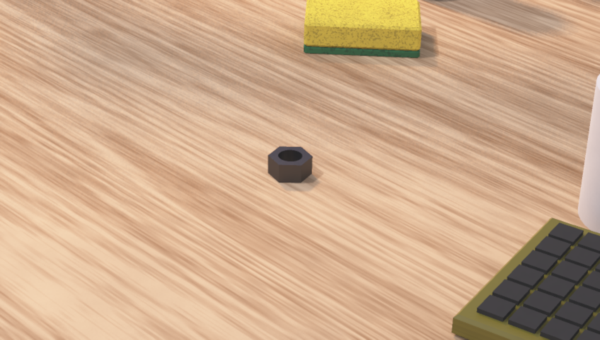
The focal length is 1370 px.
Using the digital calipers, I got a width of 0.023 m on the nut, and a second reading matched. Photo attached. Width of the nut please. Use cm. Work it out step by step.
Actual size = 2.3 cm, as given
No estimate is needed, so the answer is 2.3 cm.
